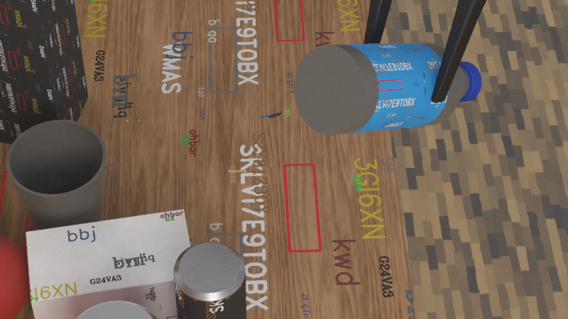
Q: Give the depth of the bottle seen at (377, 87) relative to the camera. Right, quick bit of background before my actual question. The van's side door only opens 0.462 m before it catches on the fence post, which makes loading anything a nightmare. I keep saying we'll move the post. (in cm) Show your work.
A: Real size ≈ 5.7 cm
Edge pixels: (386, 43), (389, 129)
Size in the image = √((389 − 386)² + (129 − 43)²) = 86 px
Focal length ≈ 1290 px
Distance from the camera = focal length × real size ÷ size in the image = 1290 × 5.7 ÷ 86 = 85.5 cm
